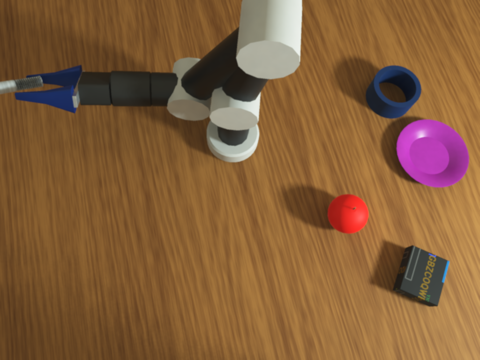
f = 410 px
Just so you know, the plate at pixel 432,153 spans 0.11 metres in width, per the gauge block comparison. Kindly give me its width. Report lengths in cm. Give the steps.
Real size = 11.0 cm (given)
So the width is 11.0 cm.
